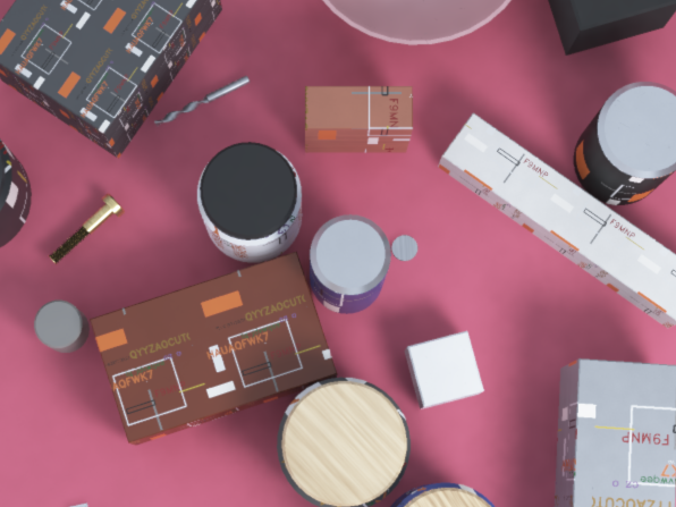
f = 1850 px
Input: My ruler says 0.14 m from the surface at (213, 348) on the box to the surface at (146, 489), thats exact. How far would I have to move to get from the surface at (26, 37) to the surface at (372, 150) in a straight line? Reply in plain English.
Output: As the crow flies, the surface at (26, 37) to the surface at (372, 150) is 0.3 m.
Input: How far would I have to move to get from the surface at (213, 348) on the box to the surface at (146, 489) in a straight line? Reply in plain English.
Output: The 3D distance between the surface at (213, 348) on the box and the surface at (146, 489) comes to 0.14 m.
